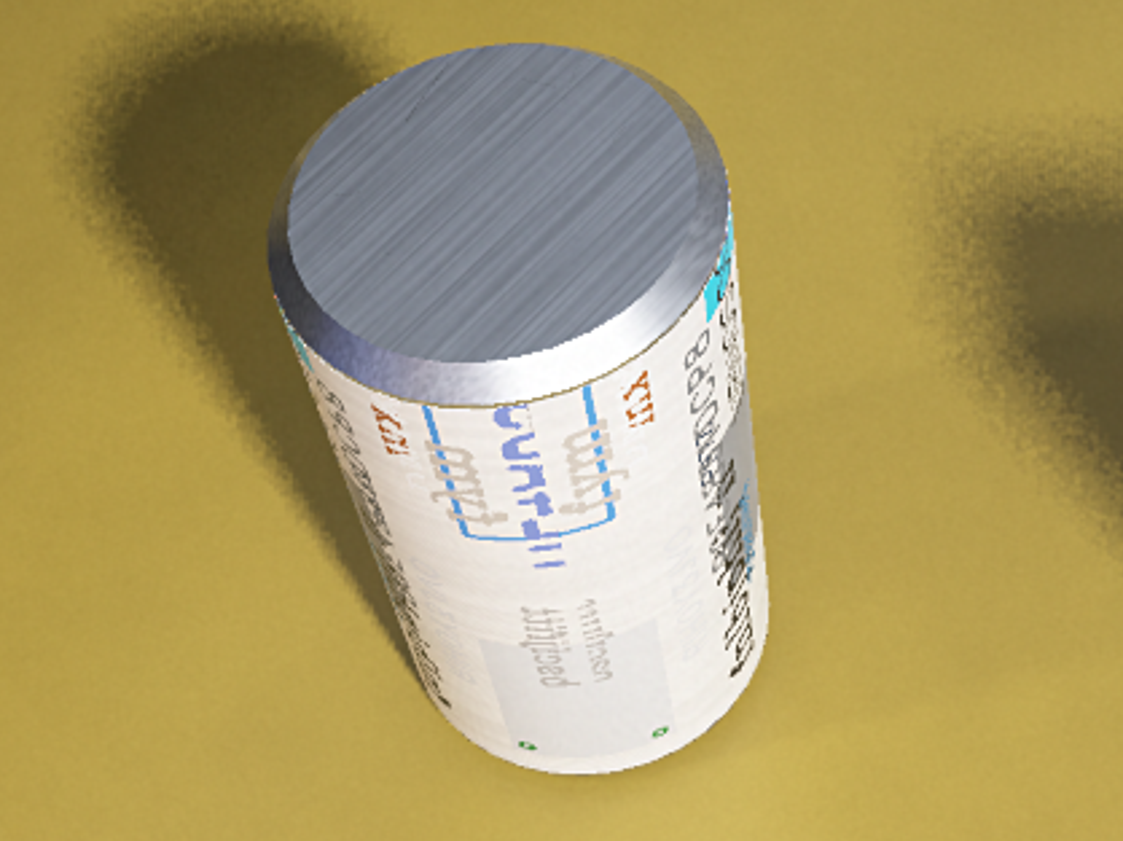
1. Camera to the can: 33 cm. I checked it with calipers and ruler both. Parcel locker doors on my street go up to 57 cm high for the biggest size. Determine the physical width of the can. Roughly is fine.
7 cm
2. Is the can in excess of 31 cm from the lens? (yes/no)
yes
